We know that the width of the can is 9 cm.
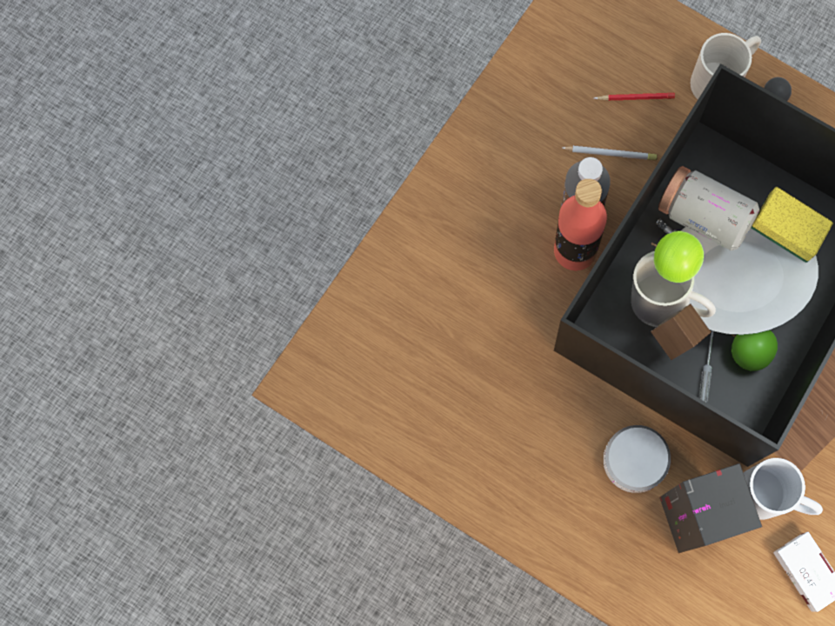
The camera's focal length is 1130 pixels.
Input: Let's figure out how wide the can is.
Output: The width of the can is 9 cm.
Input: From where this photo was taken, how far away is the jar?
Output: The distance between the lens and the jar is 155 cm.
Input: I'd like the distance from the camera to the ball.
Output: Measured from the camera, the ball is 170 cm away.
